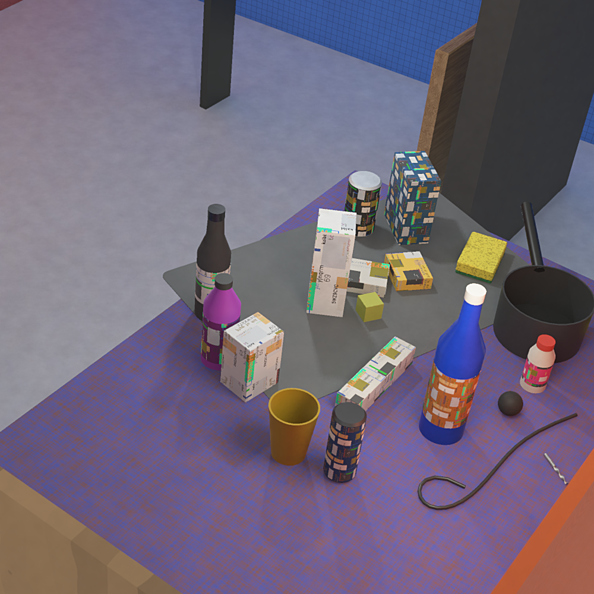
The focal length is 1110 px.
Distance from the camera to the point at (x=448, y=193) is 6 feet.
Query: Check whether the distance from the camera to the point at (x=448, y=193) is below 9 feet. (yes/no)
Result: Yes
